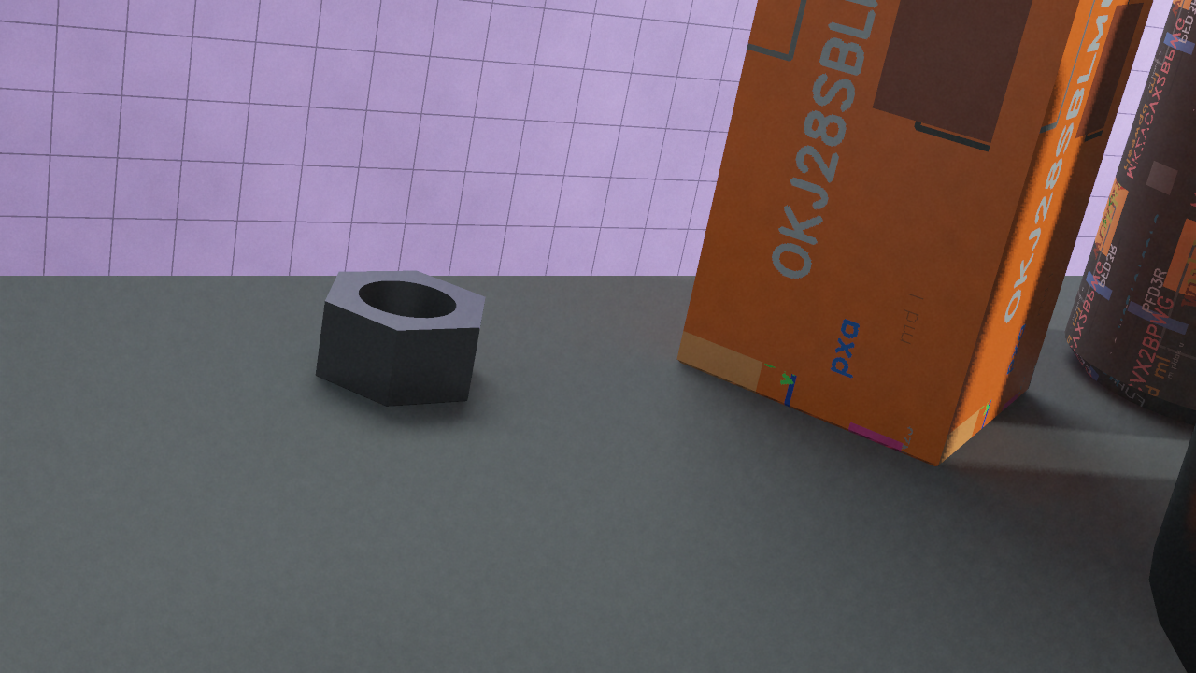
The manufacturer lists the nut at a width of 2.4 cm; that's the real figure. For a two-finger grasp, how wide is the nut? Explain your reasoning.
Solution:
Actual size = 2.4 cm (your figure)
No estimate is needed, so the answer is 2.4 cm.
